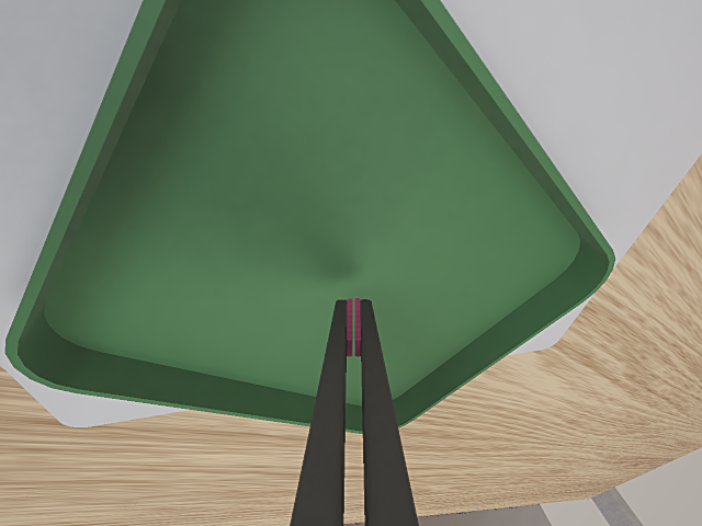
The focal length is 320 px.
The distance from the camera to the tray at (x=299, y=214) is 119 mm.
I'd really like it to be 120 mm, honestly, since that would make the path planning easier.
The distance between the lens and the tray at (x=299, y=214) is 119 mm.
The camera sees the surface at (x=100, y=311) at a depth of 126 mm.
